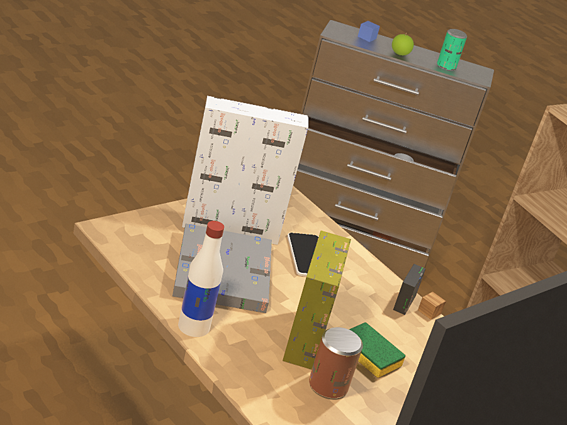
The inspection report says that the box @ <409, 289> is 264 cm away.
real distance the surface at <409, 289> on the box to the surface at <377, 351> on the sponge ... 24 cm.
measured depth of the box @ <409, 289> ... 264 cm.
